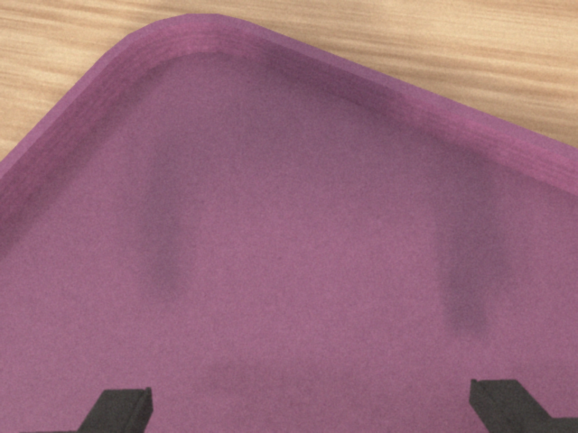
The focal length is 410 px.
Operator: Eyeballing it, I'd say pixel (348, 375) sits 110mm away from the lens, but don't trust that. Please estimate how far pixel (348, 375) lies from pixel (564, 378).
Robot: The vector from pixel (348, 375) to pixel (564, 378) has a length of 78mm.
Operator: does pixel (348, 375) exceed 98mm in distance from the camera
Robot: Yes.
